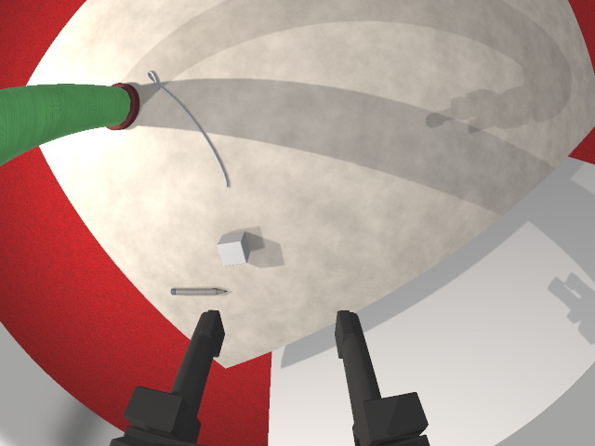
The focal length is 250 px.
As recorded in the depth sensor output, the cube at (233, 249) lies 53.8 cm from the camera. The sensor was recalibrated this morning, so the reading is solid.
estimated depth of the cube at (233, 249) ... 53.8 cm
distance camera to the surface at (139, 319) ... 181.6 cm
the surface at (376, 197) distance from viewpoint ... 56.3 cm
